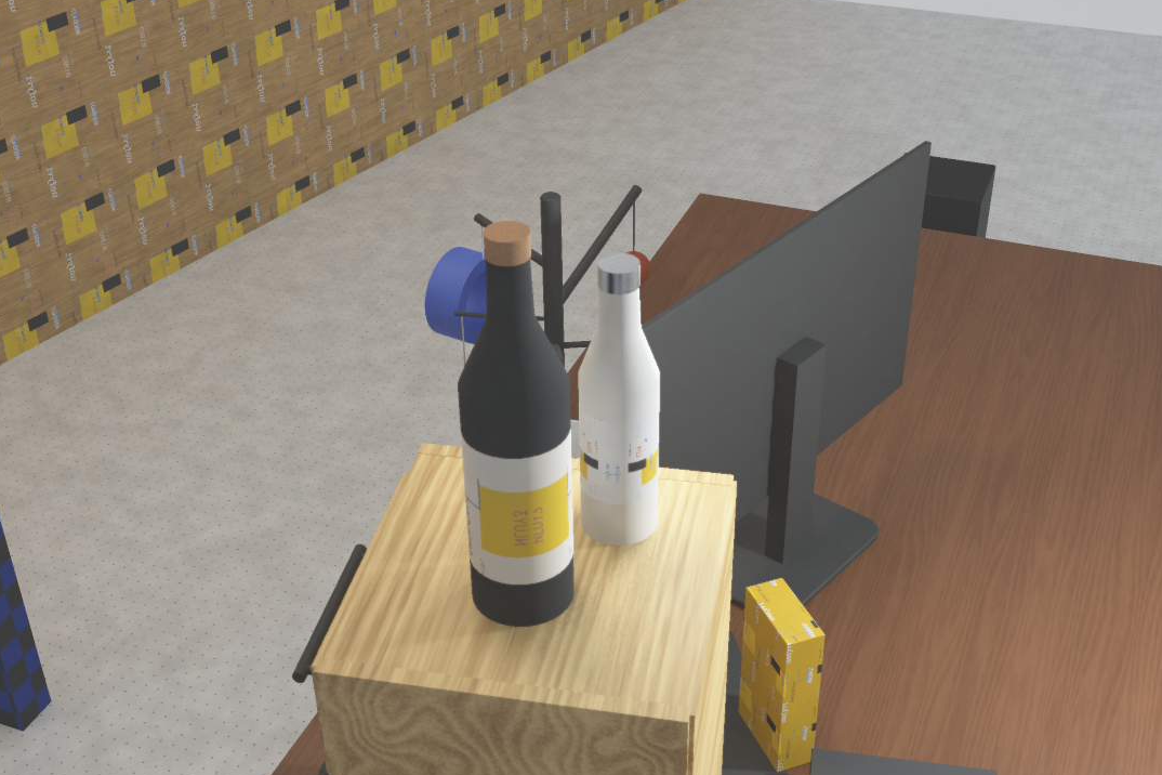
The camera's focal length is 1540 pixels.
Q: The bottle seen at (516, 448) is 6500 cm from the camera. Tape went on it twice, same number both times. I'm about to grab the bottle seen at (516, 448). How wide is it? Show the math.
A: 6500 cm can't be right, so I'll go by the picture.
Depth: about 103.3 cm
Edges: (460, 425), (569, 422)
Apparent size = sqrt((569 - 460)^2 + (425 - 422)^2) = 109 px
Real size = depth * apparent size / focal length = 103.3 * 109 / 1540 = 7.3 cm
